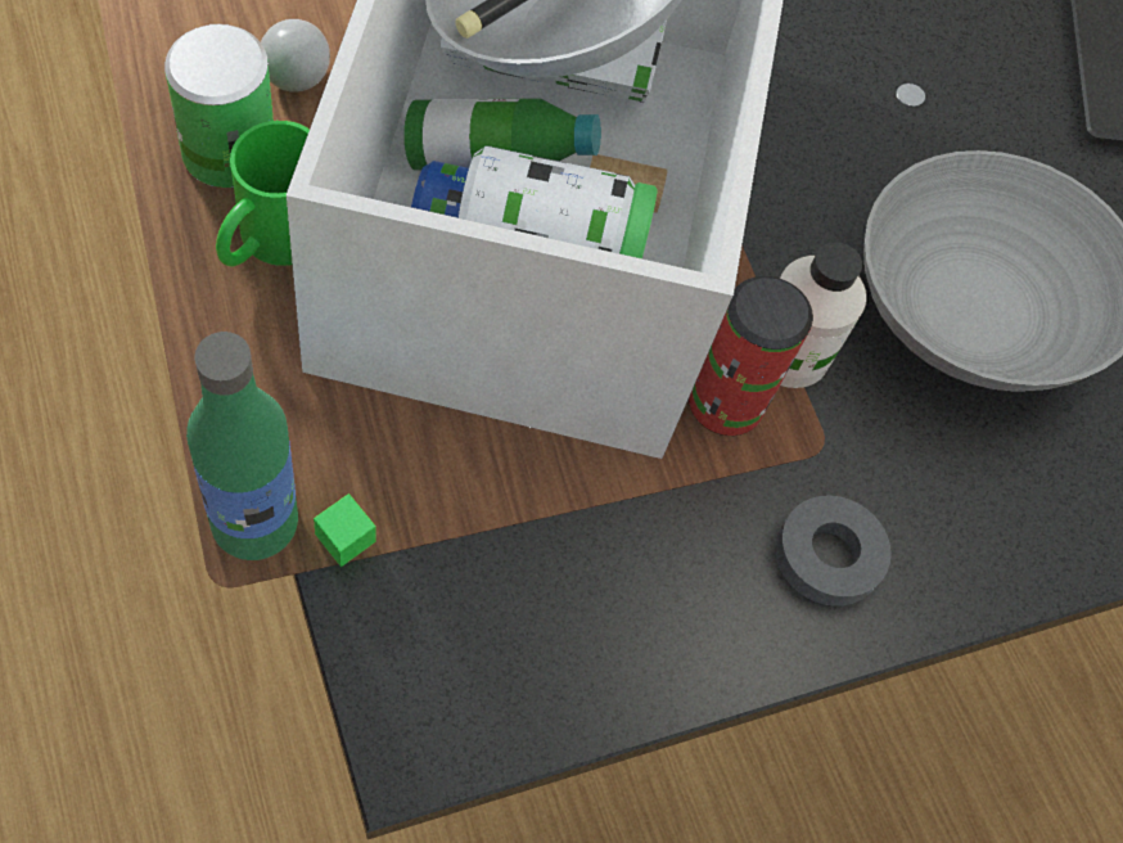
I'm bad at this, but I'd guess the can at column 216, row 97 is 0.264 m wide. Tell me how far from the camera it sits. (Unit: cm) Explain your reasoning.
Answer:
Physical span ≈ 7.0 cm
Edge pixels: (174, 113), (270, 99)
Span in the image = √((270 - 174)² + (113 - 99)²) = 97 px
Focal length ≈ 1410 px
Distance = focal length × physical span / span in the image = 1410 × 7.0 / 97 = 101.8 cm
